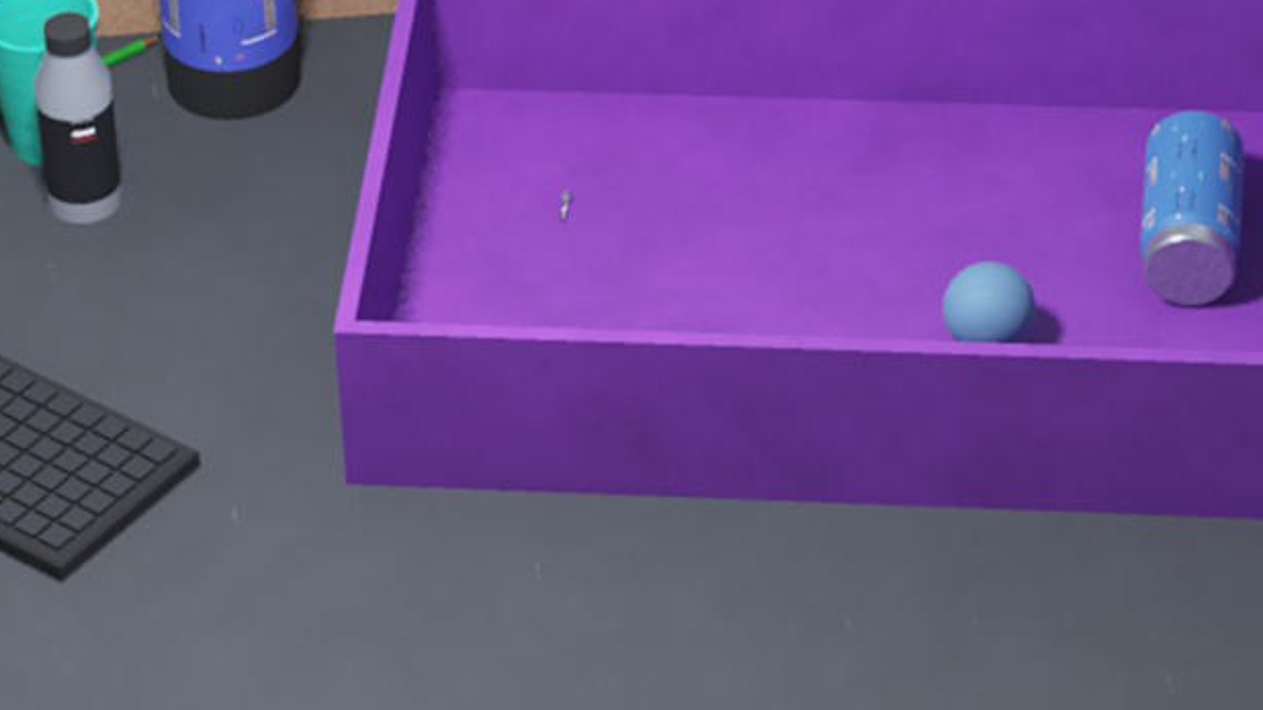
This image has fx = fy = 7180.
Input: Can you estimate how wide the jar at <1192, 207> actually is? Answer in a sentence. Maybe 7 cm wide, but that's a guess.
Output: The true width of the jar at <1192, 207> is 6 cm.
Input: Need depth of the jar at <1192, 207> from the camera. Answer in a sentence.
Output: The depth of the jar at <1192, 207> is 440 cm.
